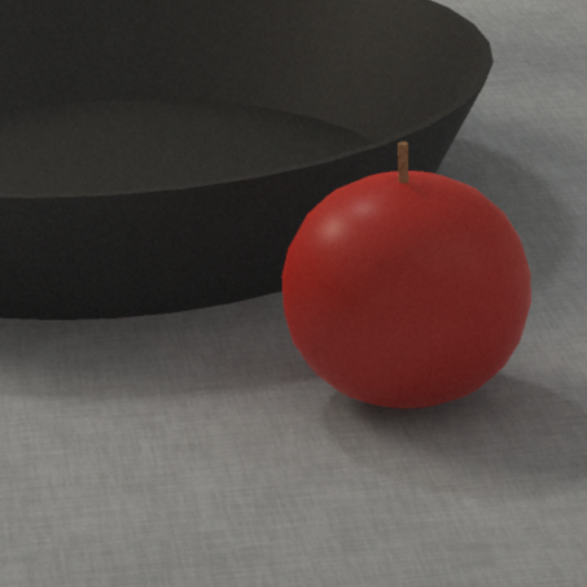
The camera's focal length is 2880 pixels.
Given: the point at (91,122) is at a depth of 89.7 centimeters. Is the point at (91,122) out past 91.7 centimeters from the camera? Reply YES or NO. NO
